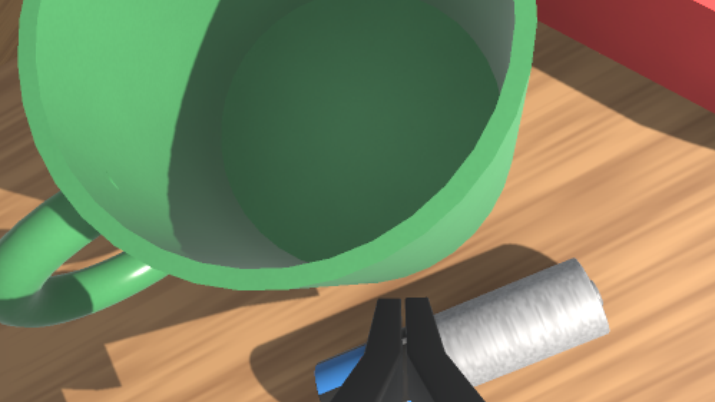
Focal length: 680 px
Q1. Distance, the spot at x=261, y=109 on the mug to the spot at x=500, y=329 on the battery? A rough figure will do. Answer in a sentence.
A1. From the spot at x=261, y=109 on the mug to the spot at x=500, y=329 on the battery it is 8 centimeters.

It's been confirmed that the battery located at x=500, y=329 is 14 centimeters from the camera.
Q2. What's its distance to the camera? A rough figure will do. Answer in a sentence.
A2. Measured from the camera, the battery located at x=500, y=329 is 14 centimeters away.

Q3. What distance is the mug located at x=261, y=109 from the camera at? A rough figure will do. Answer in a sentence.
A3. The distance from the camera to the mug located at x=261, y=109 is 17 centimeters.

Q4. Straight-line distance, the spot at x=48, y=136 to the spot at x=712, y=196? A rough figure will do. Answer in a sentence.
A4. The straight-line distance between the spot at x=48, y=136 and the spot at x=712, y=196 is 14 centimeters.

